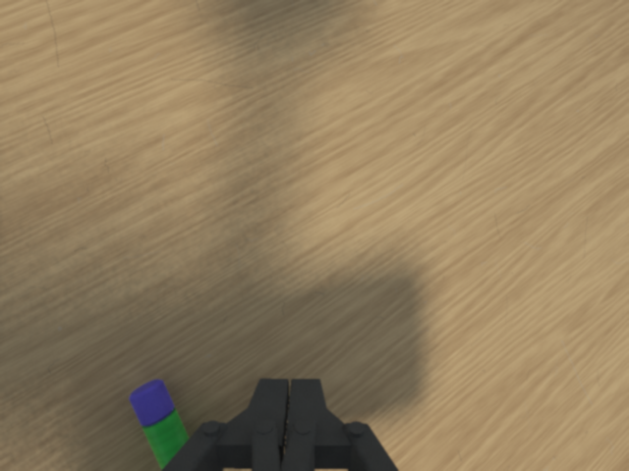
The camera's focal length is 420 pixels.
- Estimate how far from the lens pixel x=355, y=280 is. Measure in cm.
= 16.2
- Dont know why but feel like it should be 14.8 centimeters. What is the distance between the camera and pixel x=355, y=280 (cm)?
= 16.2
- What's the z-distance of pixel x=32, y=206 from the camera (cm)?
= 13.2
